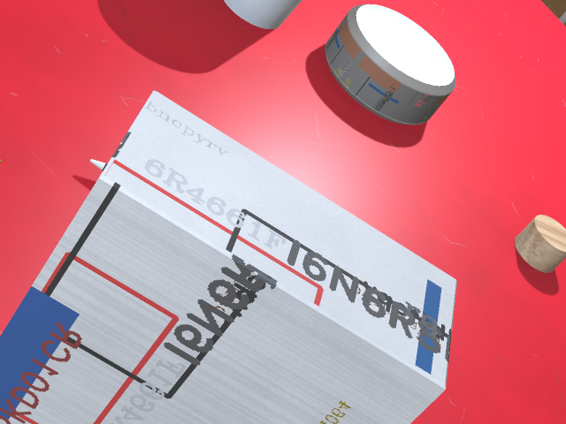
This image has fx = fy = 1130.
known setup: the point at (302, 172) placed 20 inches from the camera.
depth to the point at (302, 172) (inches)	20
